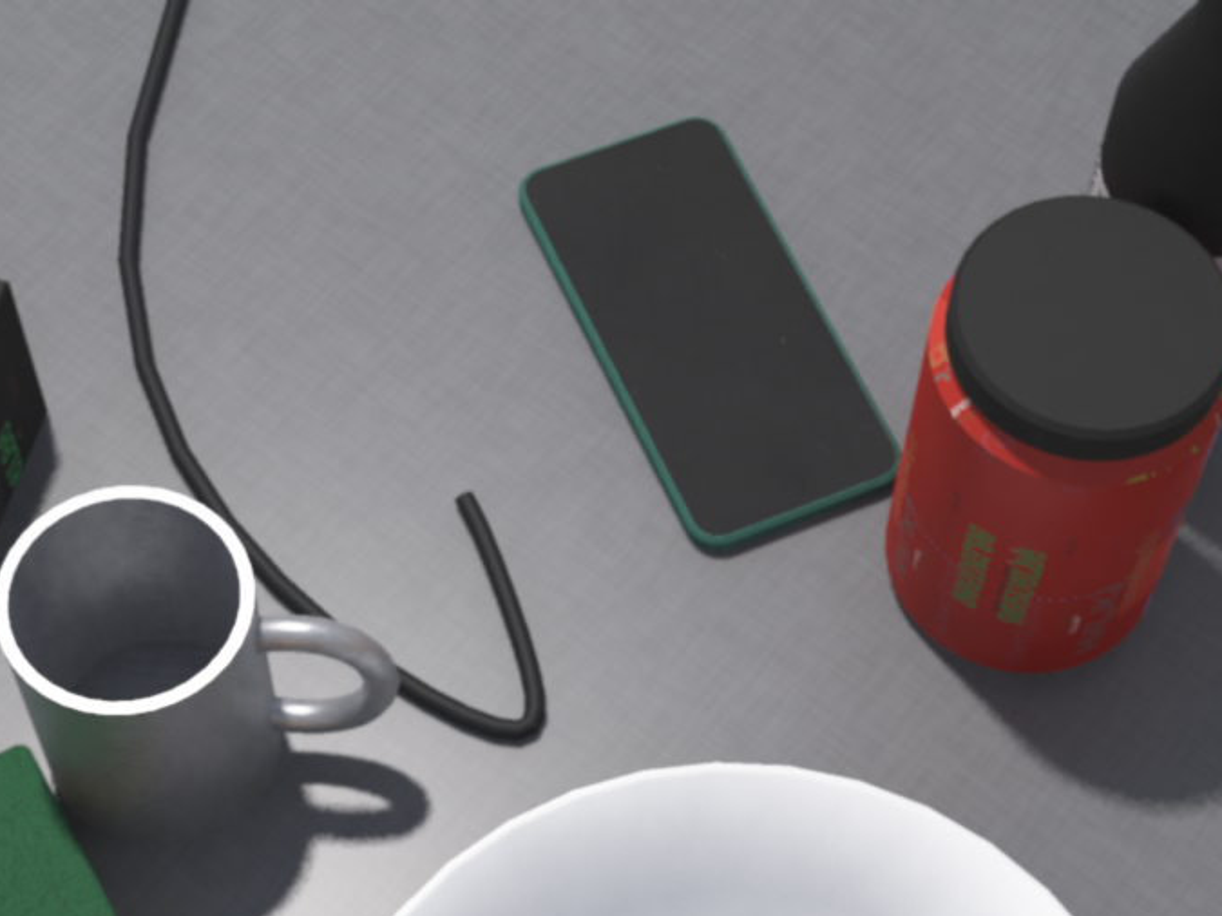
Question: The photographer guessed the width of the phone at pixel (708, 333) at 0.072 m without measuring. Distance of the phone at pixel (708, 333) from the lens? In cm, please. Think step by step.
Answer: Actual span ≈ 7.3 cm
Edges: (608, 382), (806, 280)
Span in pixels = √((806 − 608)² + (382 − 280)²) = 223 px
Focal length ≈ 2860 px
Distance from the camera = focal length × actual span ÷ span in pixels = 2860 × 7.3 ÷ 223 = 93.6 cm
